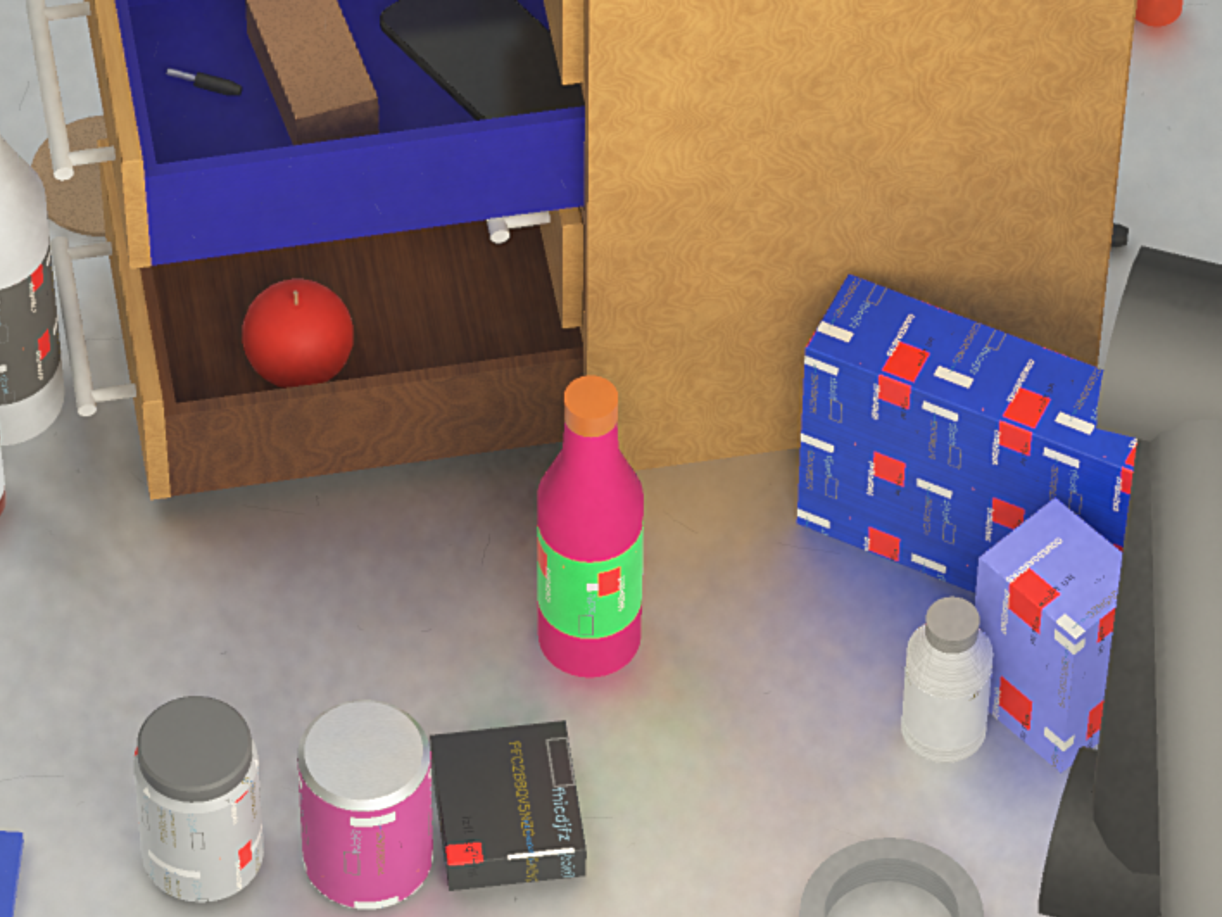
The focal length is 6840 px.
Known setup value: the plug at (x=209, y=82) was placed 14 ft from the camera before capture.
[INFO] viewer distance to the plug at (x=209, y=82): 14 ft
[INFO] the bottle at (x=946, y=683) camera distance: 14 ft
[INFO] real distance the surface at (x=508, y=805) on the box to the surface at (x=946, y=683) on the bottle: 1 ft
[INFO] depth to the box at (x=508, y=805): 14 ft
